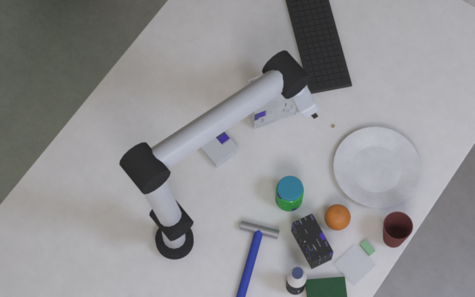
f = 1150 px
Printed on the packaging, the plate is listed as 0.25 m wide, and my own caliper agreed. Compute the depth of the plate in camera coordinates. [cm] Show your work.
Actual size ≈ 25.0 cm (your figure)
Edges: (335, 155), (419, 179)
Size in pixels = √((419 − 335)² + (179 − 155)²) = 87 px
Distance from the camera = focal length × actual size / size in pixels = 1150 × 25.0 / 87 = 330.5 cm
